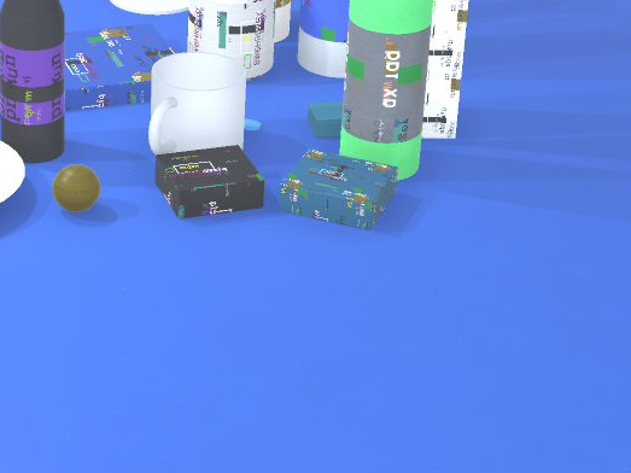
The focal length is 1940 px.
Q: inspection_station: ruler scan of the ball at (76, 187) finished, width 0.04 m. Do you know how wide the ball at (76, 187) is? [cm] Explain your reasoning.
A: Physical size = 4.0 cm, as given
No estimate is needed, so the answer is 4.0 cm.
